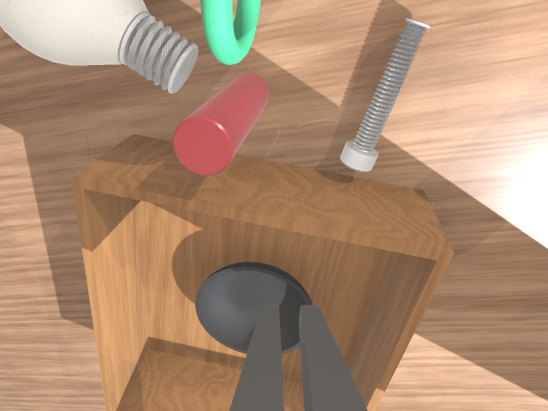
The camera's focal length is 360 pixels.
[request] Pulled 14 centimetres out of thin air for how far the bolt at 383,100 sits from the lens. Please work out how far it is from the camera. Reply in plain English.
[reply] 17.8 centimetres.
